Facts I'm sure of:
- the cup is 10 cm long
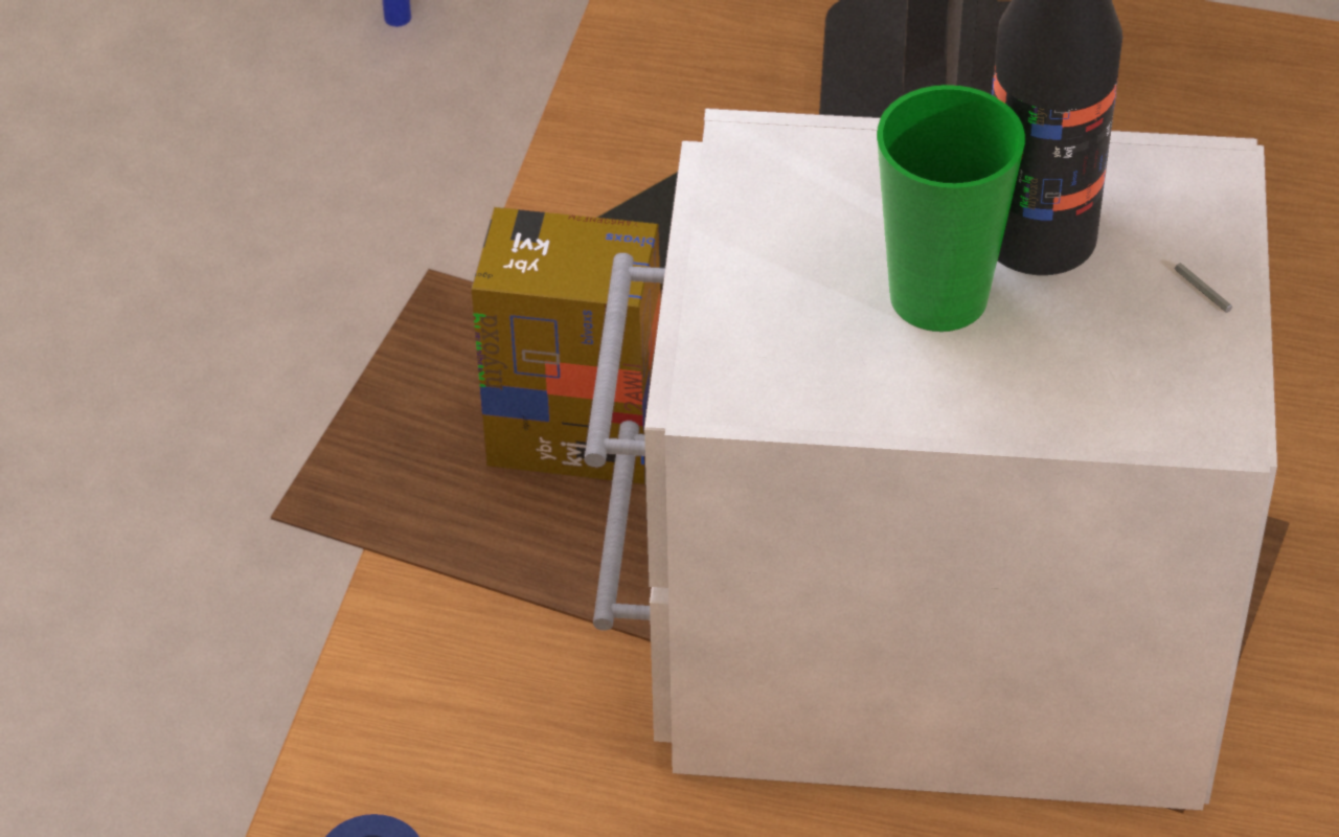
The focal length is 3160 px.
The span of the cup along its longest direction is 10 cm.
